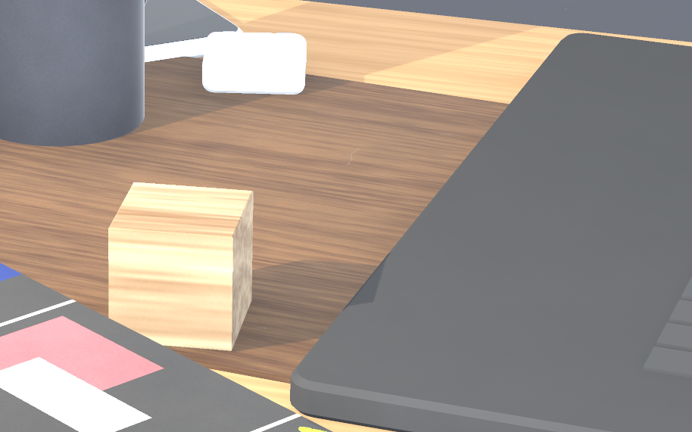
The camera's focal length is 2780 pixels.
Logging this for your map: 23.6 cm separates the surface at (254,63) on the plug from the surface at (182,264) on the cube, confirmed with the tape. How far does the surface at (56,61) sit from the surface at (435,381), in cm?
25.3
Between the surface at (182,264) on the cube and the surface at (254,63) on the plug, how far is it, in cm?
23.6
